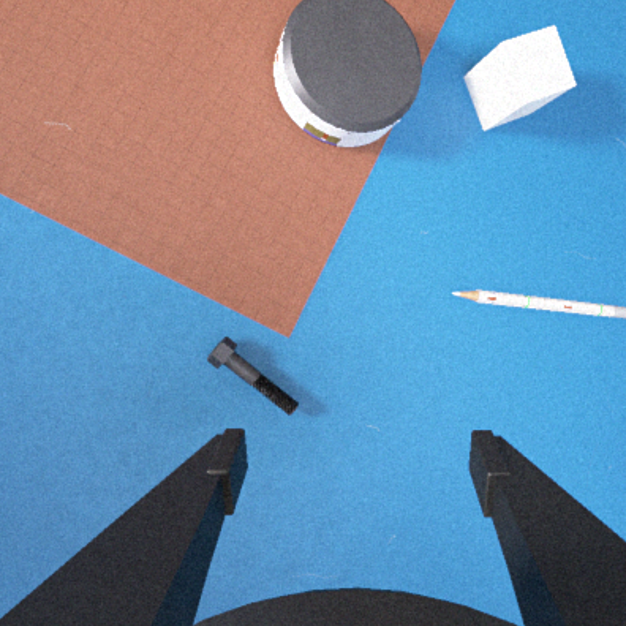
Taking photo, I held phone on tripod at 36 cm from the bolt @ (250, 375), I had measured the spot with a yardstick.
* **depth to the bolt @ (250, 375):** 36 cm
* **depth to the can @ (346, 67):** 35 cm
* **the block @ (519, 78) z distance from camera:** 37 cm
